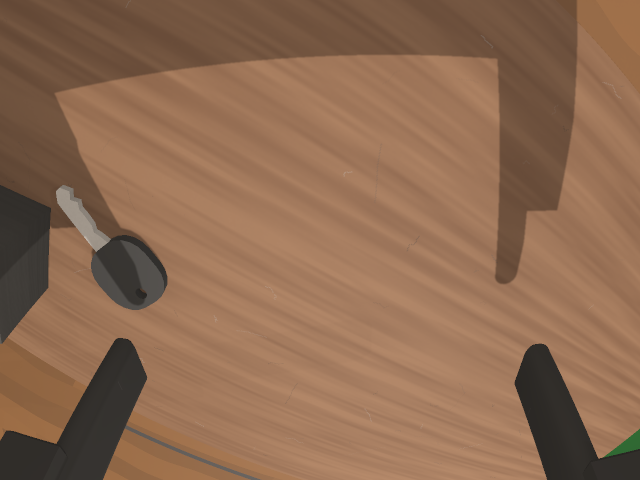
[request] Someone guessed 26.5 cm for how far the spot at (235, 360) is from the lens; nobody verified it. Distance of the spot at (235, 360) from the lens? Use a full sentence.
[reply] The spot at (235, 360) has a depth from the camera of 14 cm.
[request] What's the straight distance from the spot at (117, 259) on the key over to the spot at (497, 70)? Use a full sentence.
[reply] The vector from the spot at (117, 259) on the key to the spot at (497, 70) has a length of 11.8 cm.
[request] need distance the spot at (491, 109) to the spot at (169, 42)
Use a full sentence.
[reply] From the spot at (491, 109) to the spot at (169, 42) it is 8.2 cm.
